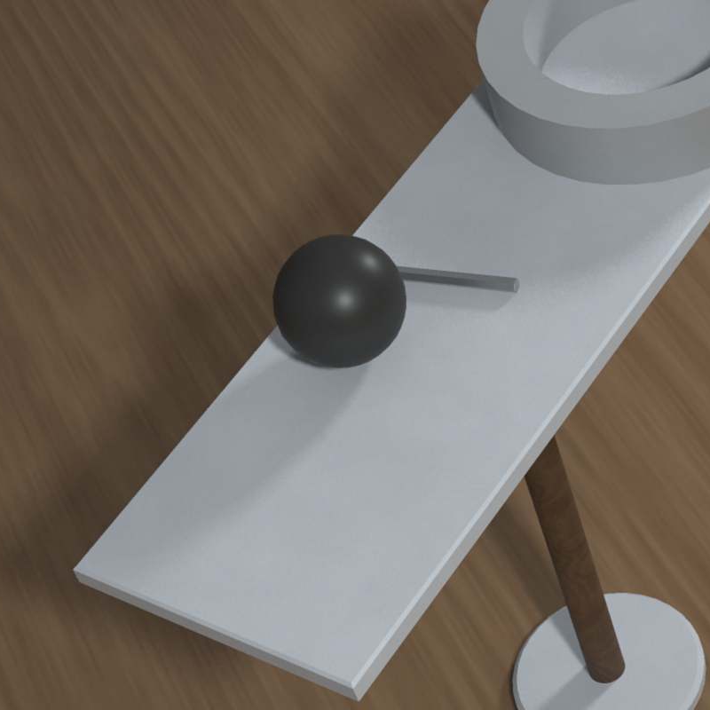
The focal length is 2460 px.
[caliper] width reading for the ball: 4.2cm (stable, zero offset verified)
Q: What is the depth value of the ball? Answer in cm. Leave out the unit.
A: 76.6
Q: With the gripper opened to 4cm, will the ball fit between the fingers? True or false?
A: false
